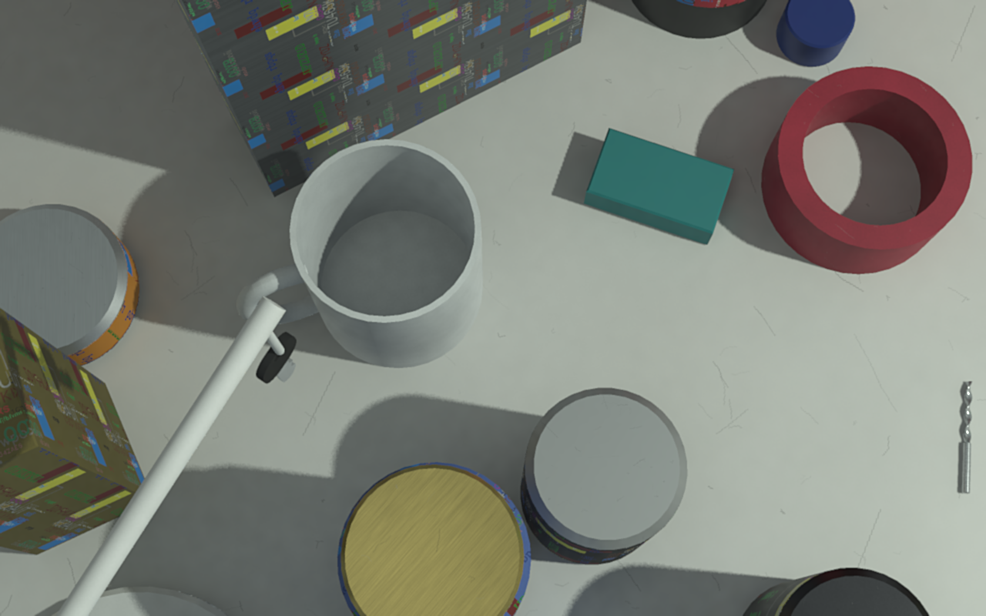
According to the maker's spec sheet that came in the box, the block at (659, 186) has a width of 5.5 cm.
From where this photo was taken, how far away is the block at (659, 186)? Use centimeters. Approximately 97.1 cm.
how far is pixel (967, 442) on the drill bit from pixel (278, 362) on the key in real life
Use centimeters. Approximately 50.9 cm.
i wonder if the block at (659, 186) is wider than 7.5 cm No.
